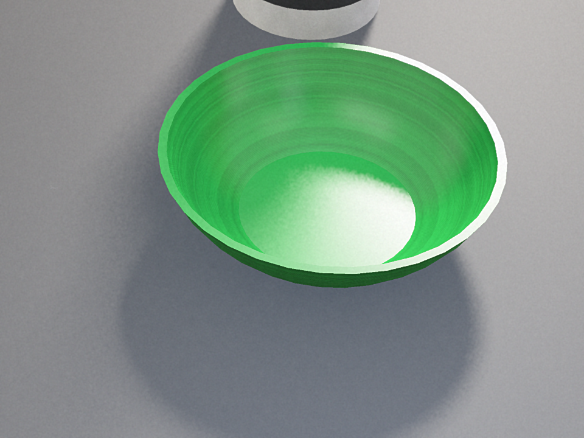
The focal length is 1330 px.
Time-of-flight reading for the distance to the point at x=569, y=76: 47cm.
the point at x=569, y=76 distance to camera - 47cm.
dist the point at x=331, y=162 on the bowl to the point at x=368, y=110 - 2cm.
